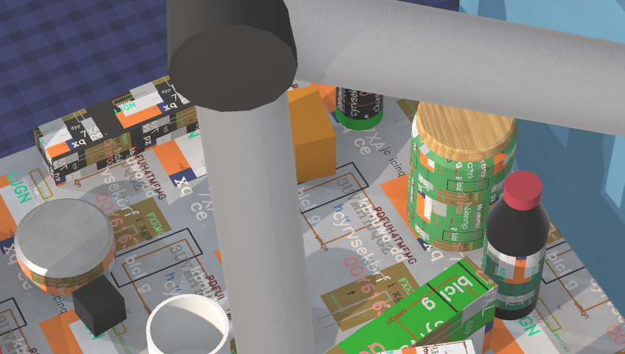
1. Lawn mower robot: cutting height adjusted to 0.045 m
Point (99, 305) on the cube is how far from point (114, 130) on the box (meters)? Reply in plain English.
Straight-line distance, point (114, 130) on the box to point (99, 305) on the cube: 0.2 m.
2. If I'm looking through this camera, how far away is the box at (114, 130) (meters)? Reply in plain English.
The box at (114, 130) has a depth from the camera of 1.7 m.
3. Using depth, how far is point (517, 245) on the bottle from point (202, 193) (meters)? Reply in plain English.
Measured point to point, point (517, 245) on the bottle and point (202, 193) are 0.3 m apart.
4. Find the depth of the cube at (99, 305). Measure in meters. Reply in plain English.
The range from the camera to the cube at (99, 305) is 1.6 m.
